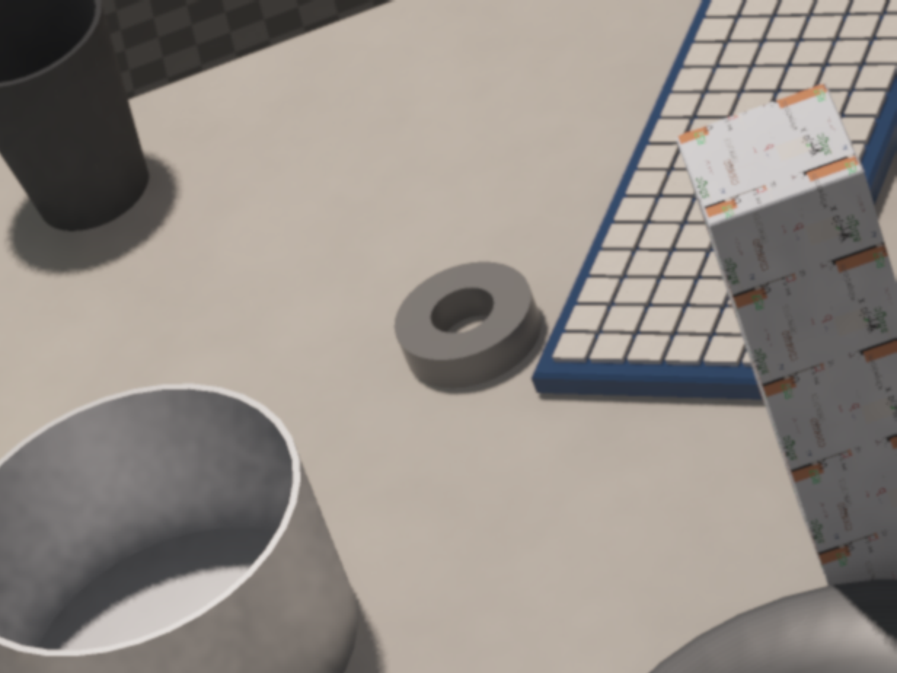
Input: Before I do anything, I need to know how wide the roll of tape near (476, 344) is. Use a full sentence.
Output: Width-wise, the roll of tape near (476, 344) comes in at 0.07 meters.
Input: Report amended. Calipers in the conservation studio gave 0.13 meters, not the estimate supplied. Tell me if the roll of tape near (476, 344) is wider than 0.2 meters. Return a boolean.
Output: False
